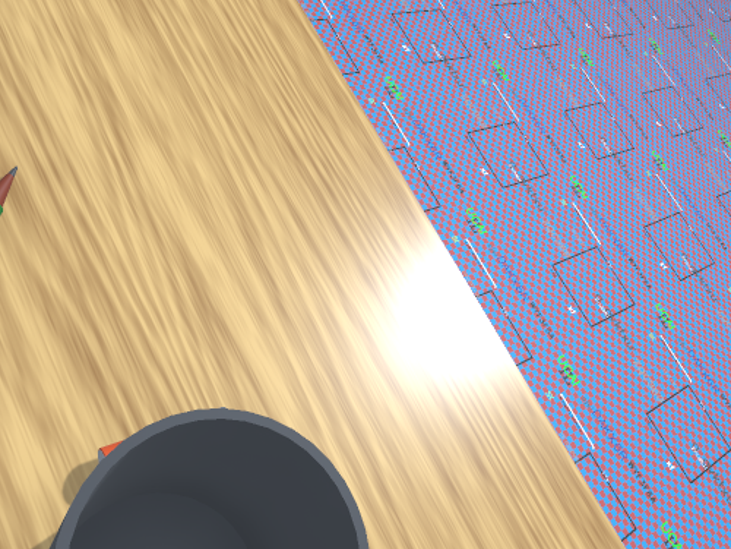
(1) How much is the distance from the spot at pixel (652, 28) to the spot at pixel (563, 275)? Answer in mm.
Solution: 1256 mm
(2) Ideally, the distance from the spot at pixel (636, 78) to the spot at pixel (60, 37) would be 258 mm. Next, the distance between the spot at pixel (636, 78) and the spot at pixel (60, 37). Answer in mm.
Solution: 2222 mm
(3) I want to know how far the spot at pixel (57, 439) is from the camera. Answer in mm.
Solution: 266 mm
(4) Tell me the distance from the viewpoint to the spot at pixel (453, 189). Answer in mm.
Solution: 1678 mm
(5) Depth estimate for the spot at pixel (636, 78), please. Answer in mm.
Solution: 2274 mm
